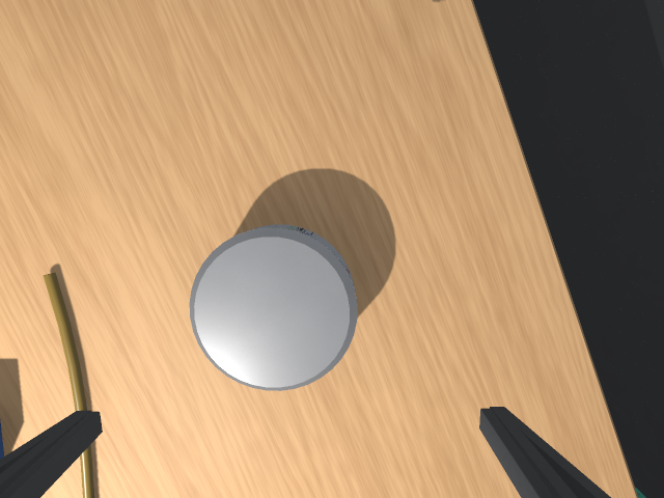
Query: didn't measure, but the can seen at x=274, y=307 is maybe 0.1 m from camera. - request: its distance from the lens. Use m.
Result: 0.18
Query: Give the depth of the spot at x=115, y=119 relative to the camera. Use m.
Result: 0.2
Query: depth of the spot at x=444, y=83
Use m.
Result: 0.2
